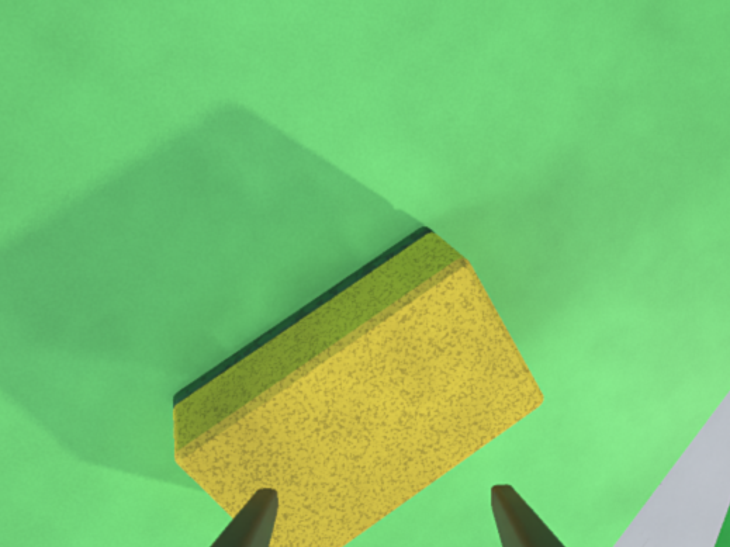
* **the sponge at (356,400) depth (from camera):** 8 in
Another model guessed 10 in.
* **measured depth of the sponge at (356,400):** 8 in
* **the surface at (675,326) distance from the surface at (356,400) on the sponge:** 6 in
